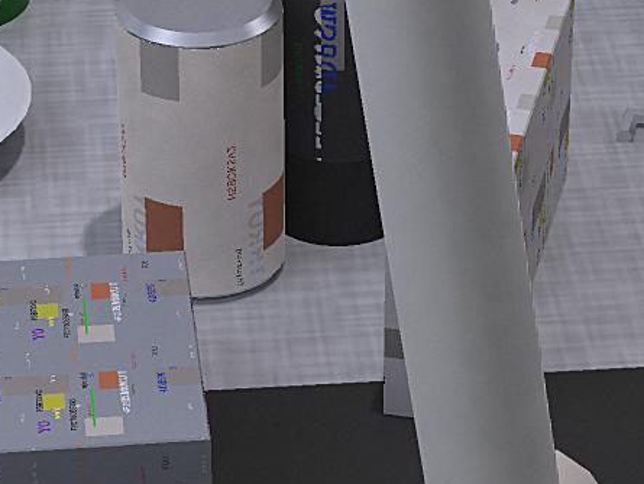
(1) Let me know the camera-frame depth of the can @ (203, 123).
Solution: The depth is 132.8 cm.
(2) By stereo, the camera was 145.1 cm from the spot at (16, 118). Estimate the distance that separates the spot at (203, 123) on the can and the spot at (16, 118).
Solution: I get 14.9 cm.
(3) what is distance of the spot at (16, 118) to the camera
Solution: The answer is 145.1 cm.
